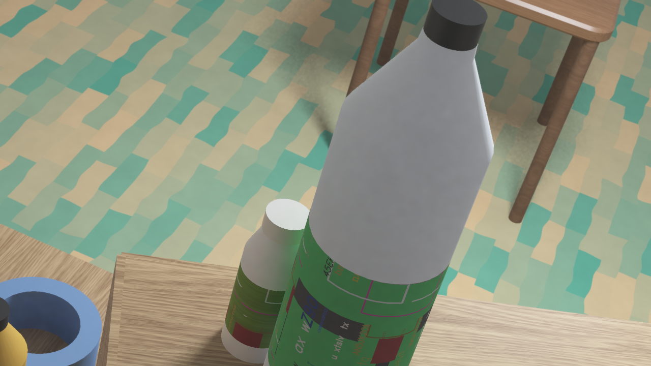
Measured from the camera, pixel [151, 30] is 110in away.
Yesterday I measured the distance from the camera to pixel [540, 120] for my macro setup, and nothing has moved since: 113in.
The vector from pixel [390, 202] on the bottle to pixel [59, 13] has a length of 86in.
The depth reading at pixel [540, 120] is 113in.
